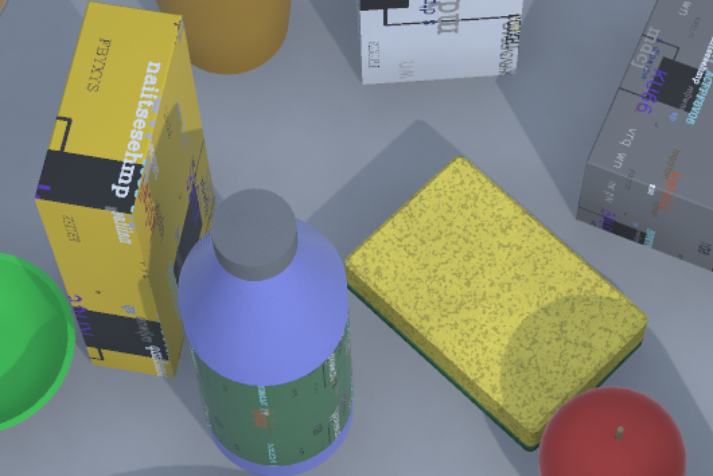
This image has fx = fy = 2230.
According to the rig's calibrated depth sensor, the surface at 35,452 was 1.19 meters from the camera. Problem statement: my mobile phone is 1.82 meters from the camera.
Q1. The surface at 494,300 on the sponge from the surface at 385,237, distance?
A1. About 0.07 meters

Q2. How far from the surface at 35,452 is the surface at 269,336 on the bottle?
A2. About 0.22 meters

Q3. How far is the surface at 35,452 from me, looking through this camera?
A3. 1.19 meters

